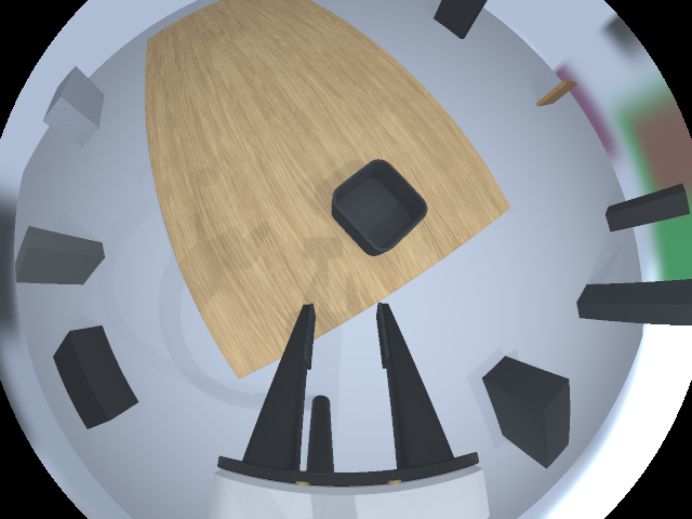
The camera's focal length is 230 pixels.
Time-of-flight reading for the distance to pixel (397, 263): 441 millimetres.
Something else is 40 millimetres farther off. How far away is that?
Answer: 481 millimetres
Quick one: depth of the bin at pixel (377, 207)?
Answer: roughly 444 millimetres
